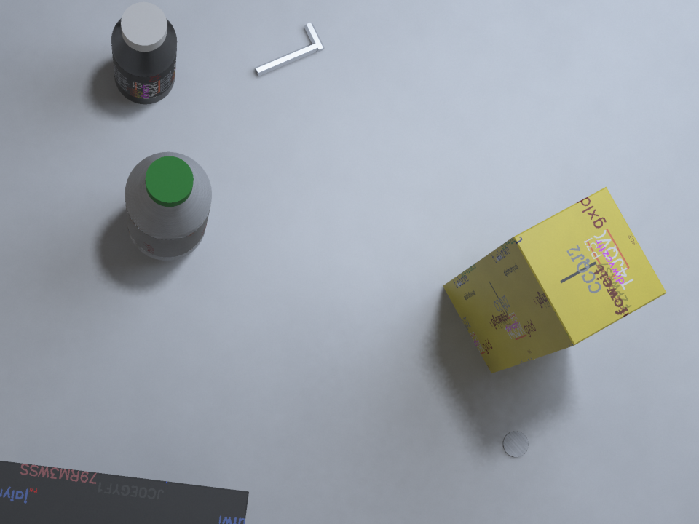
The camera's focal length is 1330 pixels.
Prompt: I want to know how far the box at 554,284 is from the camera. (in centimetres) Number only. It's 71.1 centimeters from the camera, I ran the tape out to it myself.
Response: 71.1

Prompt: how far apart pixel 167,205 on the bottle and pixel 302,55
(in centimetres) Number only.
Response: 19.1

